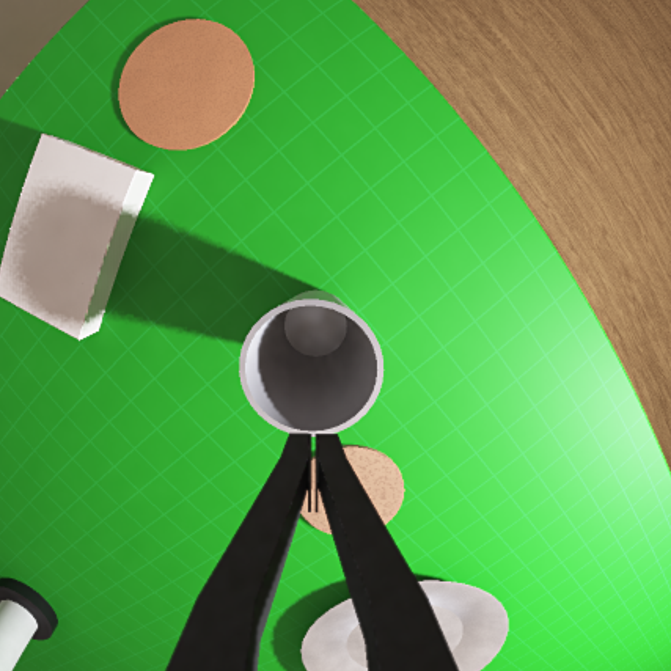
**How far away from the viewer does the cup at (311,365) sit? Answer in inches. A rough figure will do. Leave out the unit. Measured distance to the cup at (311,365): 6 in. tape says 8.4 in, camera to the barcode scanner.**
6

